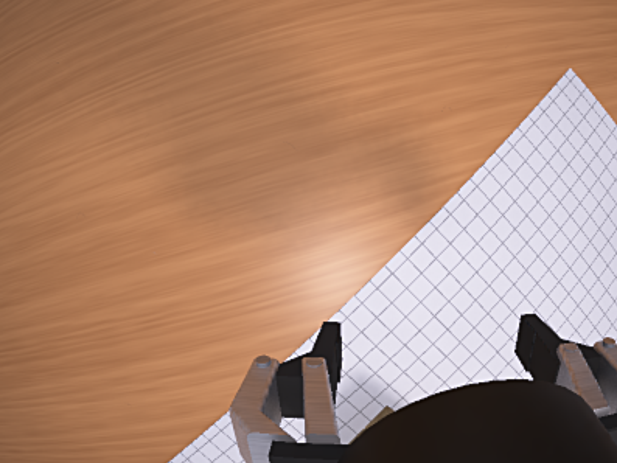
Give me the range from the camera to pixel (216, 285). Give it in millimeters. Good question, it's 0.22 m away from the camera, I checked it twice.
220 millimeters
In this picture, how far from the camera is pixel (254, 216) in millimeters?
219 millimeters
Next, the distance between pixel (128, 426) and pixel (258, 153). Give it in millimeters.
194 millimeters
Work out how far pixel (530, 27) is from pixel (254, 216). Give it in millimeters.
218 millimeters
